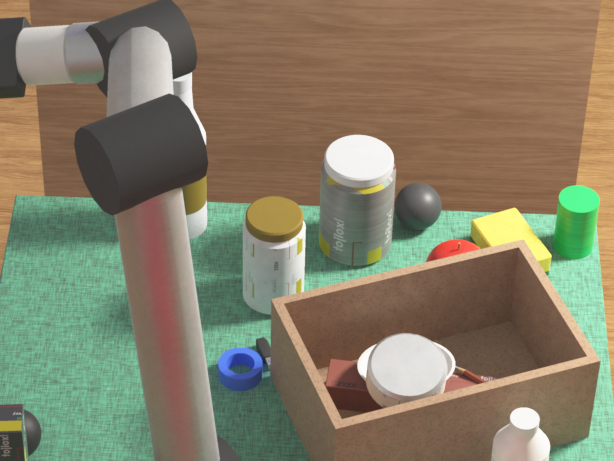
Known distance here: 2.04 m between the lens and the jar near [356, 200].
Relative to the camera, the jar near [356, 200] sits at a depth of 2.04 m.
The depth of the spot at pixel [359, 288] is 1.95 m.
